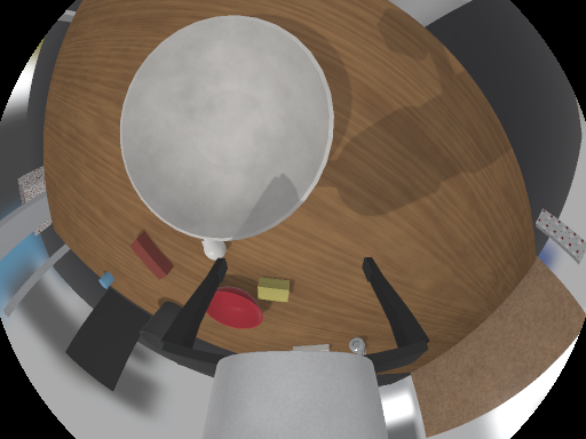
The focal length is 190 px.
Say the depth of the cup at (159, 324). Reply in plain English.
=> About 244 mm from the camera.
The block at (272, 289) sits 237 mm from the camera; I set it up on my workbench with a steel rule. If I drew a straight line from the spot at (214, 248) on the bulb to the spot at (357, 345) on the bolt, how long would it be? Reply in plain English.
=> I get 335 mm.
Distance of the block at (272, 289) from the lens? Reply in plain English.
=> That's 237 mm.
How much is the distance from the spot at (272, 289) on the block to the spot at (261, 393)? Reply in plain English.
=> 203 mm
